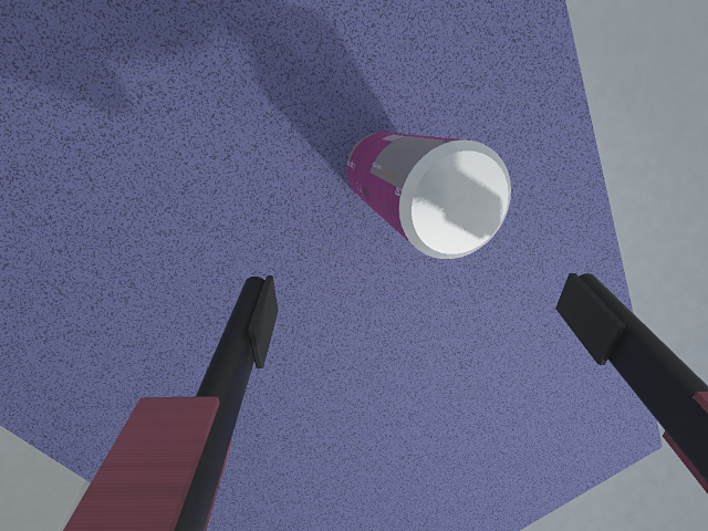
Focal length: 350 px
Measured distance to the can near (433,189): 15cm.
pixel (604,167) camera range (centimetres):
137.1
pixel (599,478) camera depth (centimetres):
50.6
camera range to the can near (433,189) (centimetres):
15
